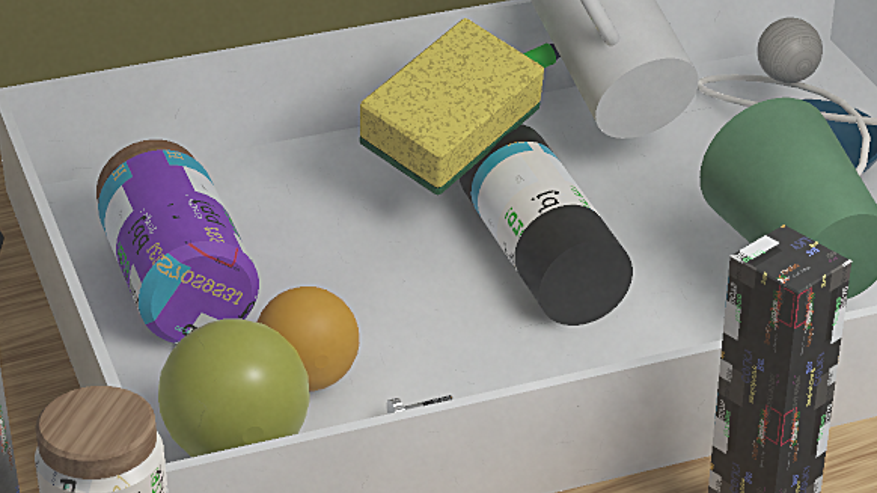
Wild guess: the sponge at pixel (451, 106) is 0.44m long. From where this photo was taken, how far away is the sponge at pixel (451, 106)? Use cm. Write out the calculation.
True span ≈ 10.7 cm
Endpoints: (385, 161), (514, 49)
Span in the image = √((514 - 385)² + (161 - 49)²) = 171 px
Focal length ≈ 2260 px
Distance = focal length × true span / span in the image = 2260 × 10.7 / 171 = 141.4 cm
